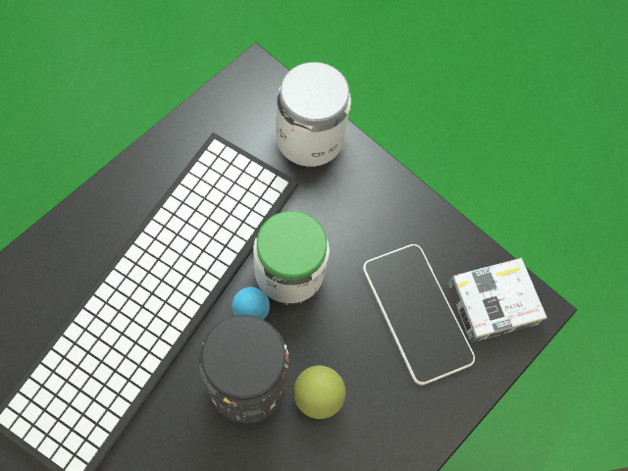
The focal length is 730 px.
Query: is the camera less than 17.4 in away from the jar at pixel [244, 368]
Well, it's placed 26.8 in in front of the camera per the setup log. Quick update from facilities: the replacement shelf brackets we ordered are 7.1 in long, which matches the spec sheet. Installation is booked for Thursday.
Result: No.
